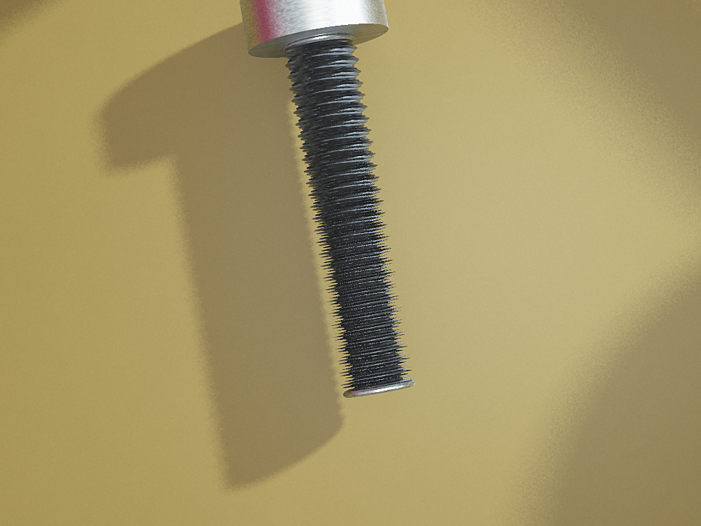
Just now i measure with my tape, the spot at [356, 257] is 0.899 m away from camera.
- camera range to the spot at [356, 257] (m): 0.899
